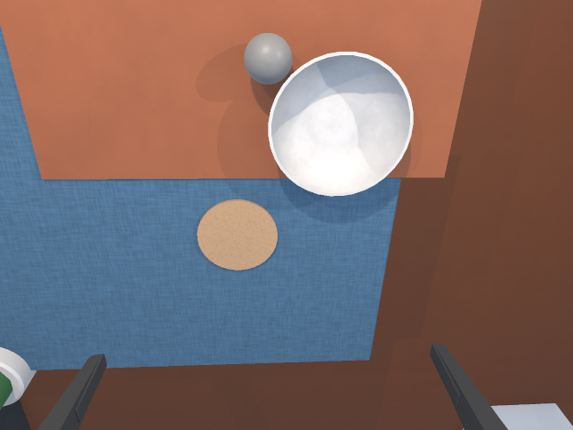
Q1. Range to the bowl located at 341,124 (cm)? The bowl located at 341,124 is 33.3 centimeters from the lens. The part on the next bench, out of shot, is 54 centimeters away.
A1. Based on your figure, 33.3 centimeters.

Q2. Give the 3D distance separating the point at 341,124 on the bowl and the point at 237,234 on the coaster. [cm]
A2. Straight line: 13.7 centimeters.

